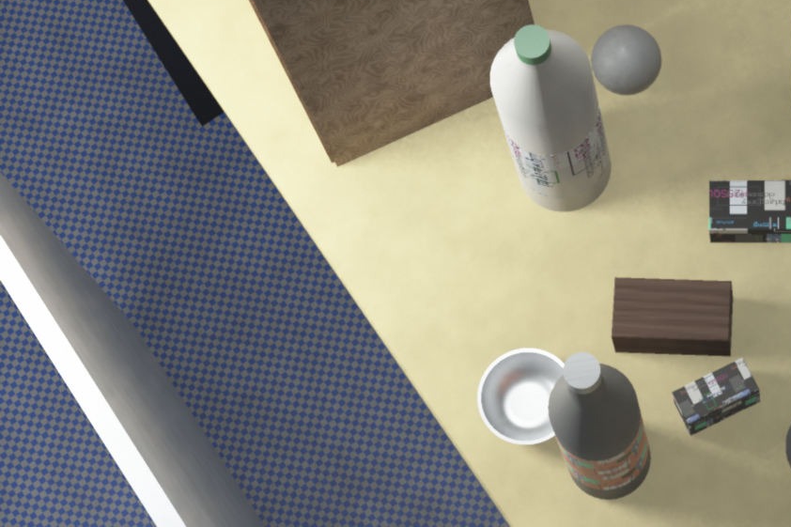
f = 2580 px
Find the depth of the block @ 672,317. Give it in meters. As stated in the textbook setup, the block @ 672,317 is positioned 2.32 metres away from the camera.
2.32 metres

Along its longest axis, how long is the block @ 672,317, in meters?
0.11 metres

